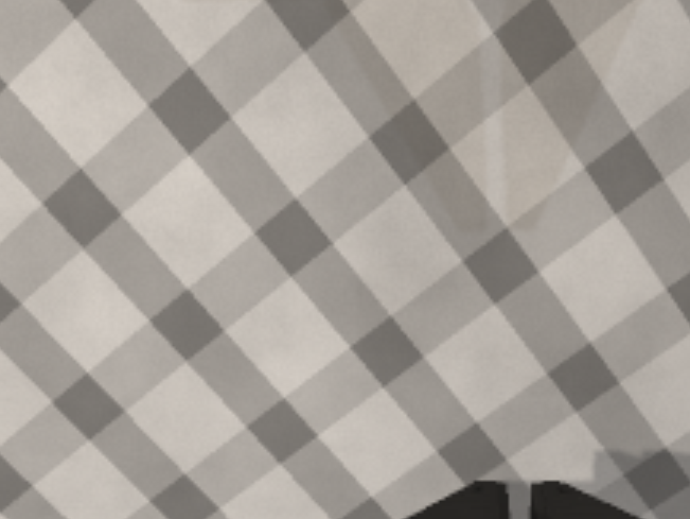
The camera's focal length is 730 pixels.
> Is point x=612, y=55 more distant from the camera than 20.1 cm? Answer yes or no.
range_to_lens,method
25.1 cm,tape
Yes
